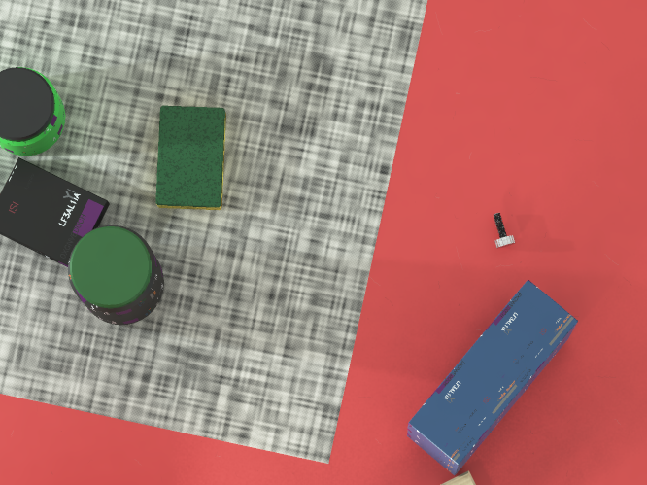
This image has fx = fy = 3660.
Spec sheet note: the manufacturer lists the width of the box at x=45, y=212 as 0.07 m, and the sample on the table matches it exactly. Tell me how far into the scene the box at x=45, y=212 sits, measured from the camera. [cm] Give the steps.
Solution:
Actual span = 7.0 cm, as given
Endpoints: (1, 191), (85, 233)
Apparent span = sqrt((85 - 1)**2 + (233 - 191)**2) = 94 px
Distance = focal length * actual span / apparent span = 3660 * 7.0 / 94 = 272.6 cm
